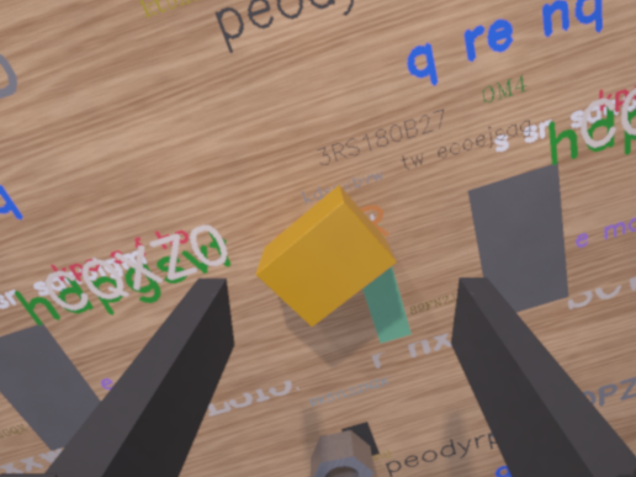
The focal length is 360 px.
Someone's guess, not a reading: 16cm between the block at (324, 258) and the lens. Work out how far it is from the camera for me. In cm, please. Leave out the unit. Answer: 14.3
